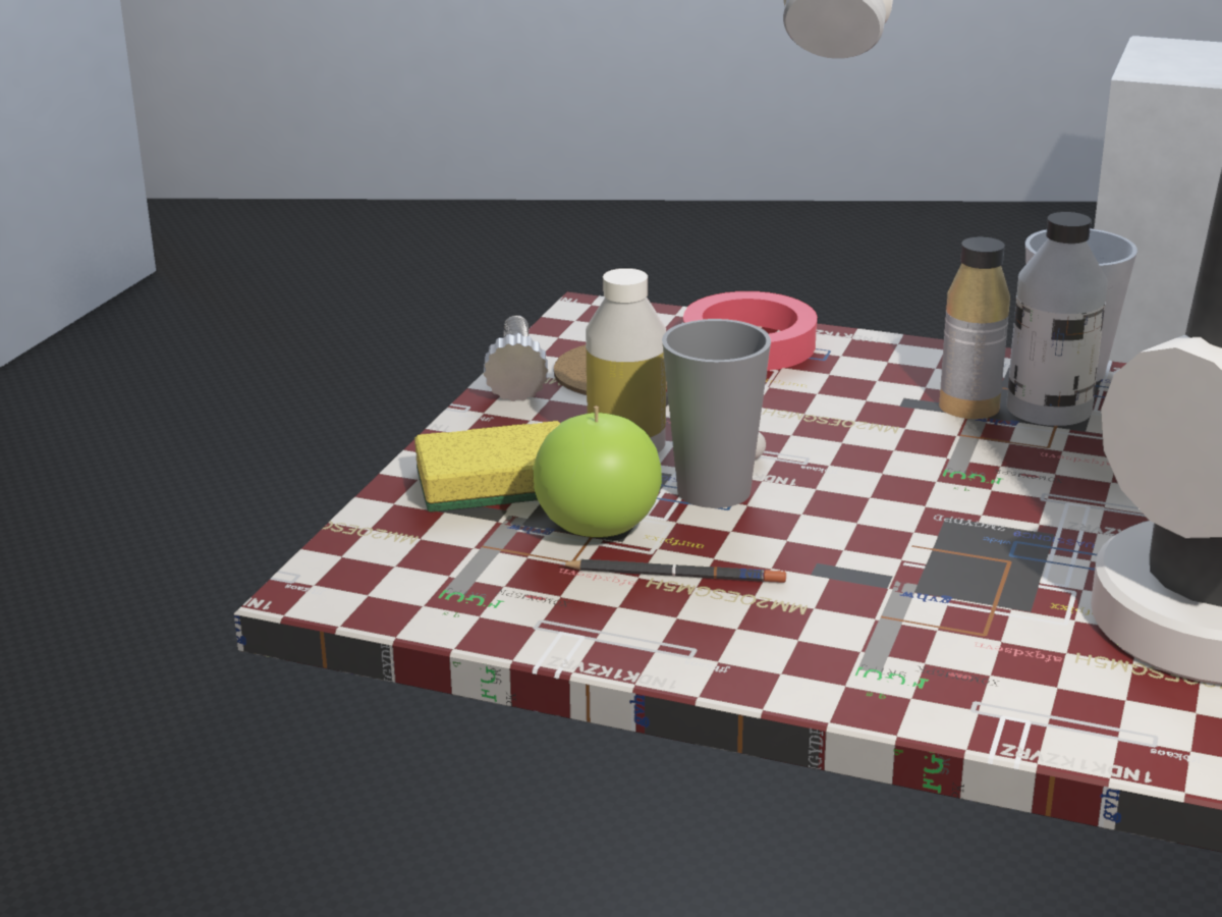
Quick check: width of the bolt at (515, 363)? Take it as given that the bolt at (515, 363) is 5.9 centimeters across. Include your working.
Real span ~ 5.9 cm, as given
Answer: 5.9 cm
